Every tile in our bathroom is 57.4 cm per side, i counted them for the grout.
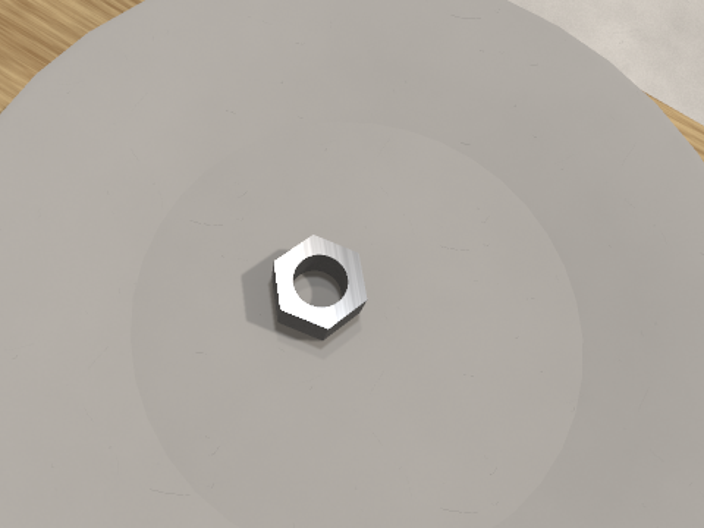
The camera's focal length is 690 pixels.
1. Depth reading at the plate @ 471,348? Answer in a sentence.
It's about 21.8 cm away.
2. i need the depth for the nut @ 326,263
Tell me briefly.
Close to 21.2 cm.
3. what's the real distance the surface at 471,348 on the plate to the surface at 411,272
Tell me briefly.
3 cm or so.
